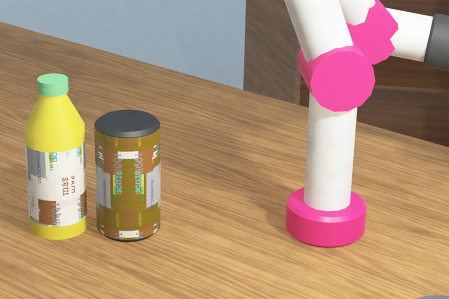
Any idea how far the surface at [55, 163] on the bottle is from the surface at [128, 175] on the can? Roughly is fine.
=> 3 inches
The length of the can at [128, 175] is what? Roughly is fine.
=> 5 inches
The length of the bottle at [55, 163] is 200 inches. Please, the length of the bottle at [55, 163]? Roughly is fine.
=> That 200 inches doesn't fit this picture. I'd estimate 7 inches.
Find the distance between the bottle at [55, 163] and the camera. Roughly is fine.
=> 43 inches
